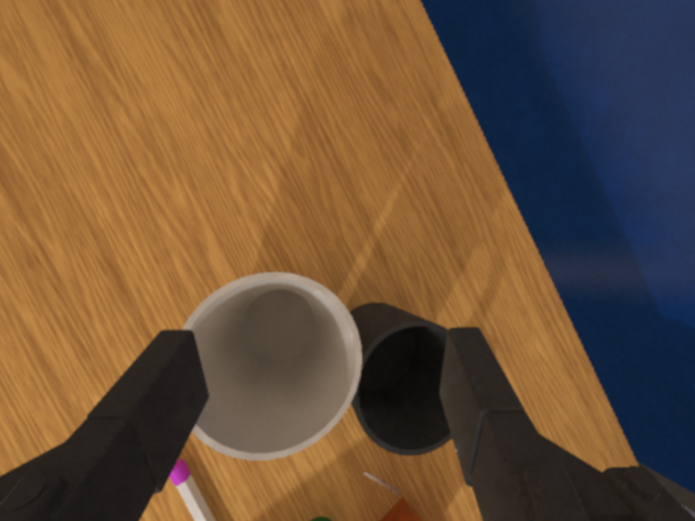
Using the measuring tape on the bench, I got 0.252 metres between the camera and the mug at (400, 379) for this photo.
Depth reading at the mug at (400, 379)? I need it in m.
0.252 metres.

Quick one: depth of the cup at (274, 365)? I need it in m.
Approx. 0.23 metres.

